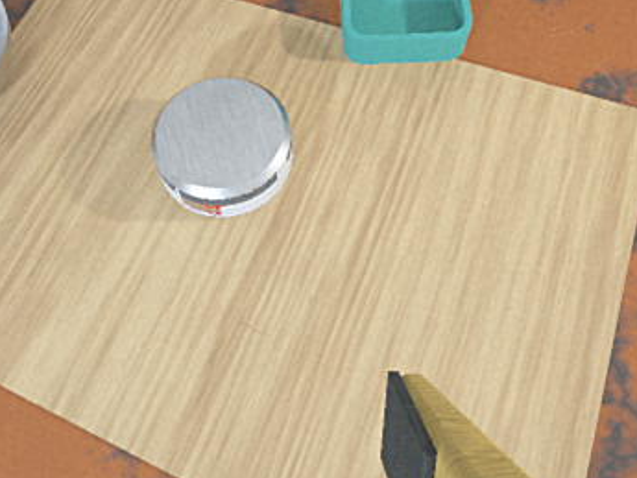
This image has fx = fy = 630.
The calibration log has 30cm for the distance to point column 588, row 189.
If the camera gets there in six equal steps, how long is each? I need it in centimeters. That would be 5cm.
